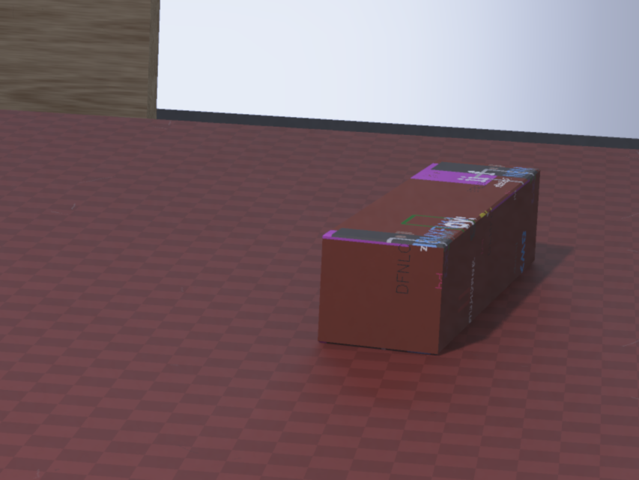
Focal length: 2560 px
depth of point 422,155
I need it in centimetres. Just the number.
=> 137.8
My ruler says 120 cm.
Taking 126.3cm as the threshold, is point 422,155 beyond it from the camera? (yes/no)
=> No
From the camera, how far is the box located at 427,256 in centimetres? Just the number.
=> 81.2
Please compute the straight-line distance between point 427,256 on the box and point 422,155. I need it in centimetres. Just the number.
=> 39
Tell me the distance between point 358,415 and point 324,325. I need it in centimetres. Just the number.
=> 8.6
